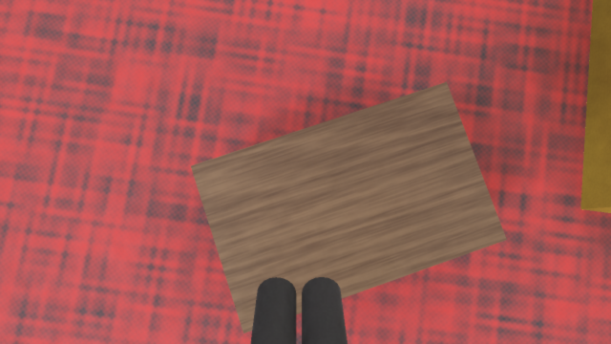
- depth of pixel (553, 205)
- 0.202 m
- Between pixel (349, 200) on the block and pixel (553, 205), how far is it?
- 0.101 m
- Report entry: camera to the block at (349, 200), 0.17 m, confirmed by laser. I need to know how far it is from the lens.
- 0.17 m
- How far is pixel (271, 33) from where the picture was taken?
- 0.226 m
